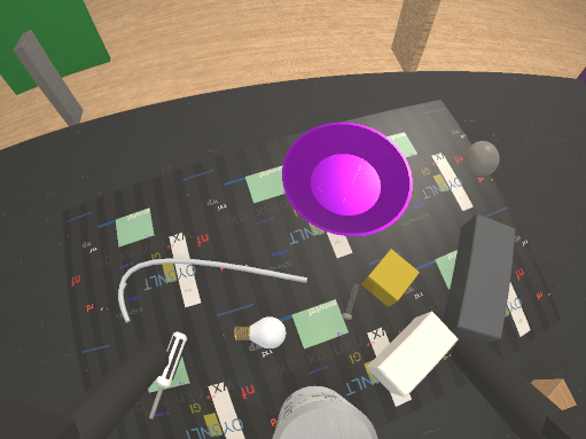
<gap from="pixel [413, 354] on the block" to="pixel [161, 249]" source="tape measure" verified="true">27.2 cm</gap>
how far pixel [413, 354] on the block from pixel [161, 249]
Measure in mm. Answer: 272 mm
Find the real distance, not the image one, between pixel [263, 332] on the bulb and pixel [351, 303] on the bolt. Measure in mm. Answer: 91 mm
